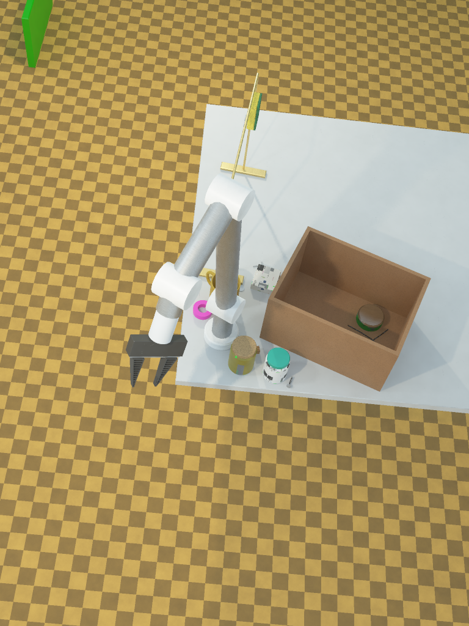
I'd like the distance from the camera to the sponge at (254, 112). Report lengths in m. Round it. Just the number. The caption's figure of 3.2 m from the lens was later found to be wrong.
2.5
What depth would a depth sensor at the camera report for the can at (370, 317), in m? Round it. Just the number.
2.6
